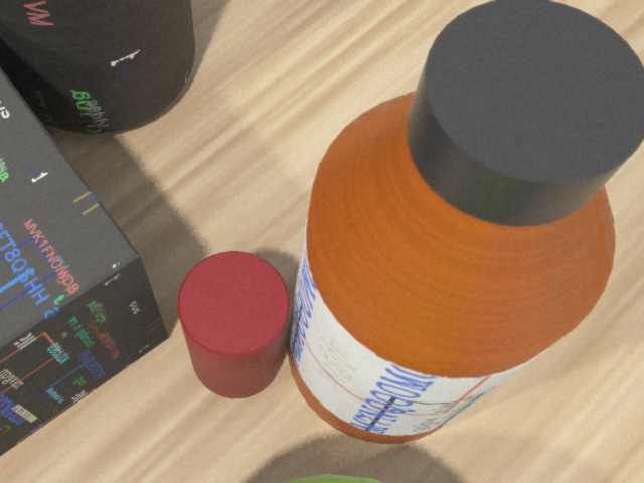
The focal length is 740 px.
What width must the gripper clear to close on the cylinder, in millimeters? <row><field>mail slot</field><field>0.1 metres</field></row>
25
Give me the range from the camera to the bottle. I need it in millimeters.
109
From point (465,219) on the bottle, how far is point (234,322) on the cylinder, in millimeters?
75
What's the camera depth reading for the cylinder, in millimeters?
172
